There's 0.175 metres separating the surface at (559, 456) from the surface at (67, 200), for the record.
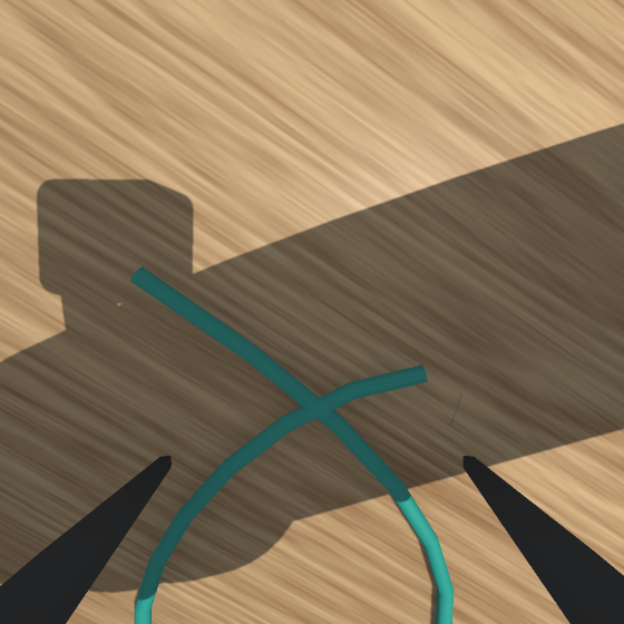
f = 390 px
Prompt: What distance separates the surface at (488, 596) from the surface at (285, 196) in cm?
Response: 15.3 centimetres.

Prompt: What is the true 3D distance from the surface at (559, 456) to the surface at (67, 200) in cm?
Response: 17.5 centimetres.

